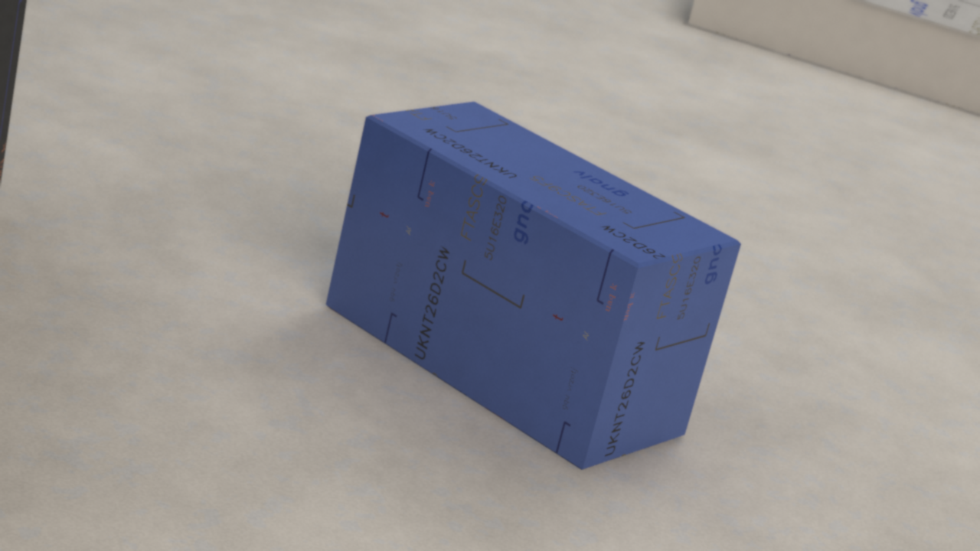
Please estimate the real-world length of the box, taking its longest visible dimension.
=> Estimated 10.1 cm.
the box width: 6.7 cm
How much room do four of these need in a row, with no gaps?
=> That comes to 26.8 cm.
